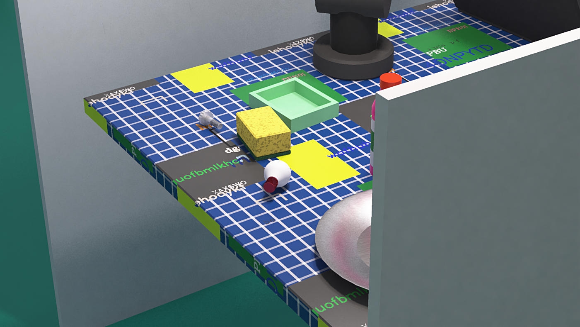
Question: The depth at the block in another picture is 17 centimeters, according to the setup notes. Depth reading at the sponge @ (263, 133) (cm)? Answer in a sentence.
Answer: The depth at the sponge @ (263, 133) is 165 centimeters.

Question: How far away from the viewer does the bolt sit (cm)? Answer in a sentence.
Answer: Seen from the camera, the bolt lies at a depth of 174 centimeters.

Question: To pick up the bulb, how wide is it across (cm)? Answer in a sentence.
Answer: Width-wise, the bulb comes in at 4 centimeters.

